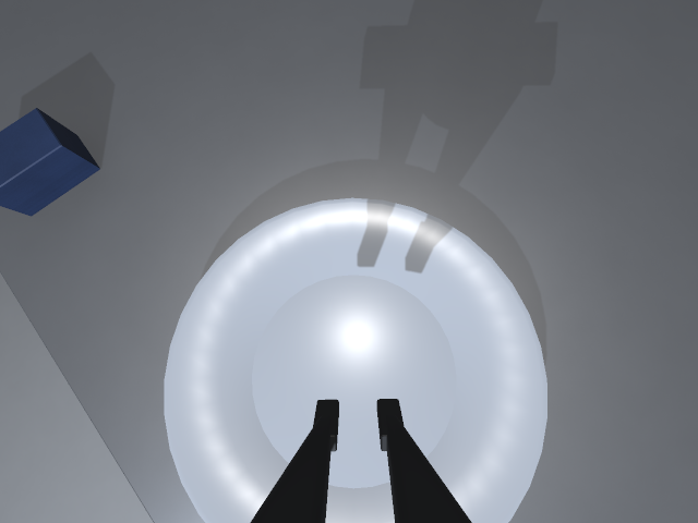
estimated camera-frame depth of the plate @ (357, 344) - 227mm
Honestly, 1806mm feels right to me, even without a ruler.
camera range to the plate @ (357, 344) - 227mm
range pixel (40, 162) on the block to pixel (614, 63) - 405mm
